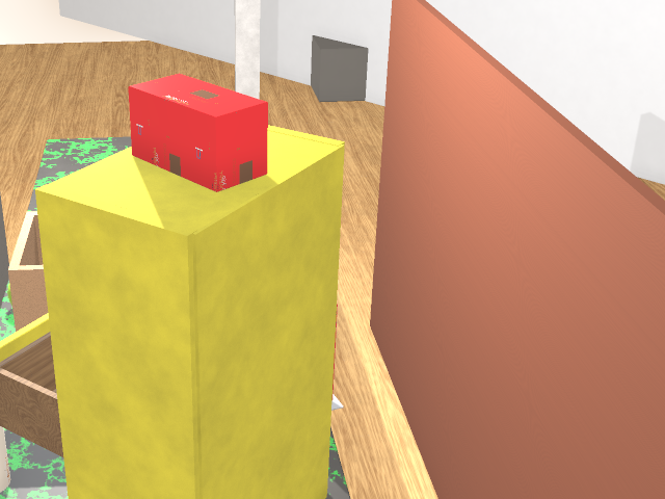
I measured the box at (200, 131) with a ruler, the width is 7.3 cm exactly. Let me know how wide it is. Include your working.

Real size ≈ 7.3 cm, as given
Answer: 7.3 cm
